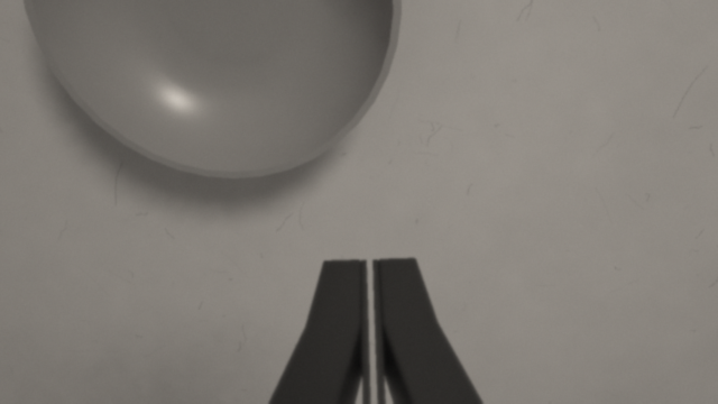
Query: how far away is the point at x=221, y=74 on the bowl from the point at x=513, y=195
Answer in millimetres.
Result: 147
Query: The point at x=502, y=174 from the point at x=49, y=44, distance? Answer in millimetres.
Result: 195
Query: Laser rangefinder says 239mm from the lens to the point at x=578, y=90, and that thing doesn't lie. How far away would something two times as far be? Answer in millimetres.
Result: 478
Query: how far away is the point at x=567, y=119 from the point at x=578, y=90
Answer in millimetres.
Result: 14
